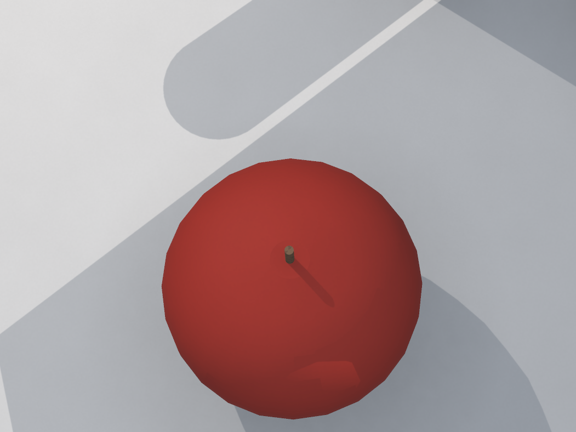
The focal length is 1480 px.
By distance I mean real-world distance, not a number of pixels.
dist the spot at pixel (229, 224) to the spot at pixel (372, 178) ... 86 mm.
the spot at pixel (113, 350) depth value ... 476 mm.
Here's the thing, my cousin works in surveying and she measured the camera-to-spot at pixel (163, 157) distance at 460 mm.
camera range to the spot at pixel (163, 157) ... 460 mm.
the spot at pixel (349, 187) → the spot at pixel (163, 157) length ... 84 mm.
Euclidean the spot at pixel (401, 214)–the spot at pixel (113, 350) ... 96 mm.
